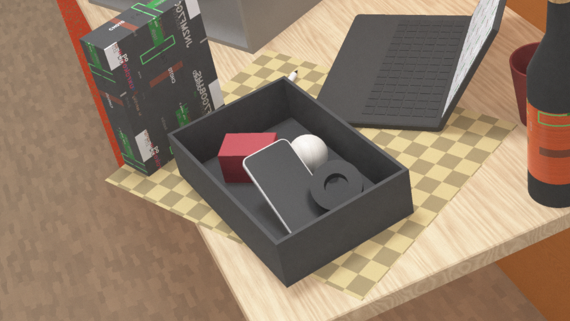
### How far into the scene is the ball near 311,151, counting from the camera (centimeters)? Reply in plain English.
Measured from the camera, the ball near 311,151 is 126 centimetres away.

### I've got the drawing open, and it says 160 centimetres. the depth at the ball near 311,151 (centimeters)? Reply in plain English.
The distance between the lens and the ball near 311,151 is 160 centimetres.

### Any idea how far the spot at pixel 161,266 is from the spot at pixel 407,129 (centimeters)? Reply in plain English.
The direct distance between the spot at pixel 161,266 and the spot at pixel 407,129 works out to 177 centimetres.

